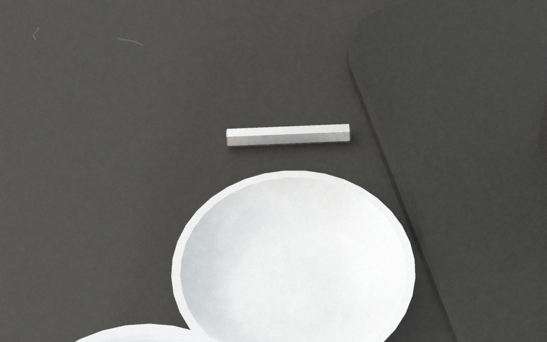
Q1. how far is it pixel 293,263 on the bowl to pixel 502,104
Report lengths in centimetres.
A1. 10.2 centimetres

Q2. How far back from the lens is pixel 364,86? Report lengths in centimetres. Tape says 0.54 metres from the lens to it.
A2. 54 centimetres

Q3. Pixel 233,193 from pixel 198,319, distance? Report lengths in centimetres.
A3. 5.1 centimetres

